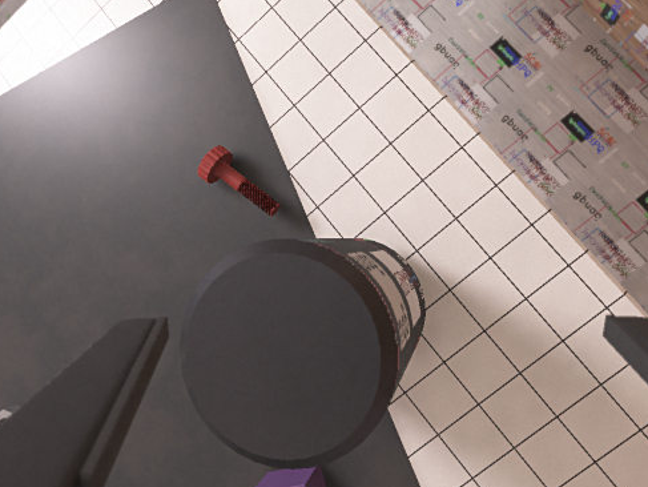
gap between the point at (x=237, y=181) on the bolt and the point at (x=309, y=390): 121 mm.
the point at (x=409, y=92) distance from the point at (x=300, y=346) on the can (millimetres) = 134
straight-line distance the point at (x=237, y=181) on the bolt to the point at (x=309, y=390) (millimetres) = 121
